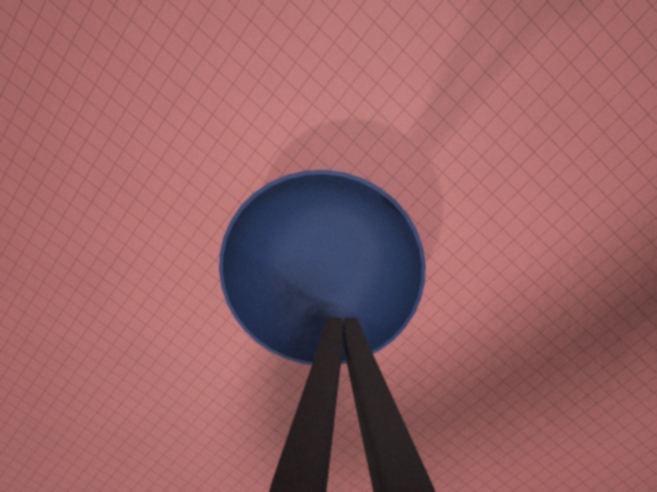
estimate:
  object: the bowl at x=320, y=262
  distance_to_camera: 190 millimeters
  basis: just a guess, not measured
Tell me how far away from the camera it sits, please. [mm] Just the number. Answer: 242
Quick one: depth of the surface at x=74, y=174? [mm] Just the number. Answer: 236
